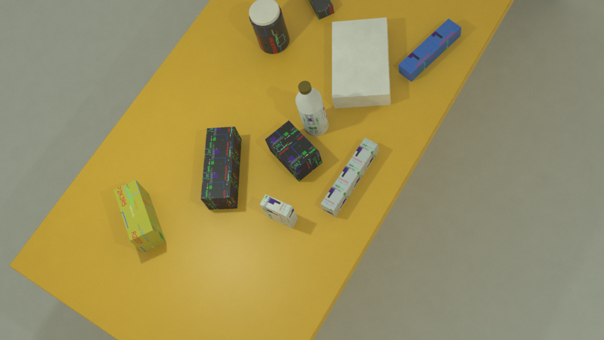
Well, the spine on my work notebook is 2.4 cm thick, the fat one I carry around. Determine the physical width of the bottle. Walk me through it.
Depth ≈ 163.8 cm
Opposite edges: (299, 111), (323, 104)
Span in pixels = √((323 - 299)² + (111 - 104)²) = 25 px
Focal length ≈ 680 px
Actual span = depth · span in pixels / focal length = 163.8 · 25 / 680 = 6.0 cm
